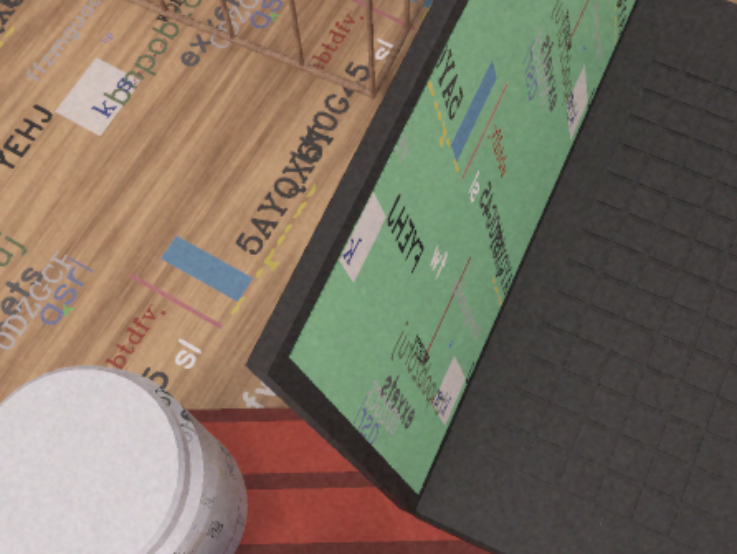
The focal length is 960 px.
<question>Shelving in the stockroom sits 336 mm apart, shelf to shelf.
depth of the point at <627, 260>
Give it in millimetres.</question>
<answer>510</answer>
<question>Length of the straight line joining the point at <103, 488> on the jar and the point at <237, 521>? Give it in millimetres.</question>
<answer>116</answer>
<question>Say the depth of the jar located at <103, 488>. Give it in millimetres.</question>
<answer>349</answer>
